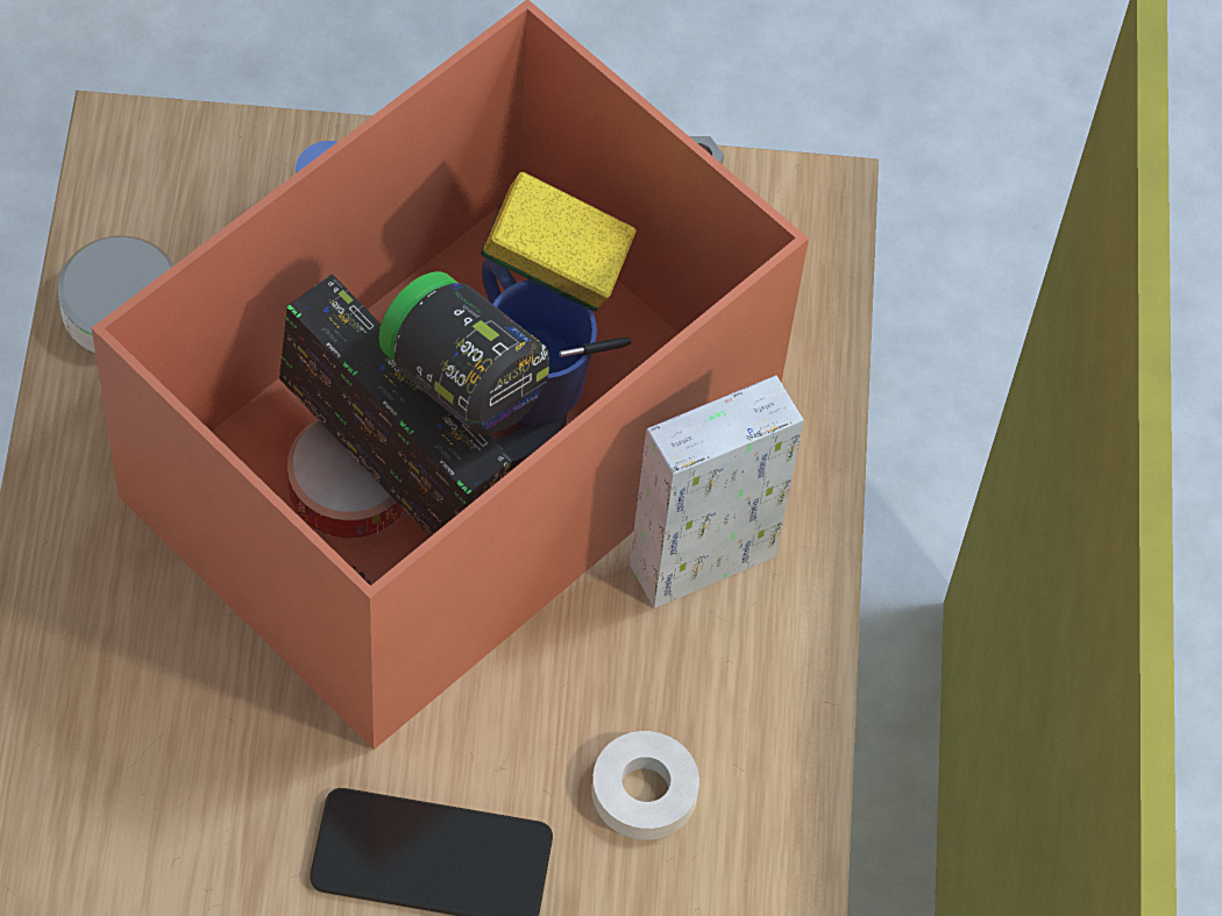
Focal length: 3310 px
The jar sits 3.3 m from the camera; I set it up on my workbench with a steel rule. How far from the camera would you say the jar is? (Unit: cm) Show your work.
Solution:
Depth ~ 330.0 cm, as given
There's nothing to calculate: the depth is 330.0 cm.
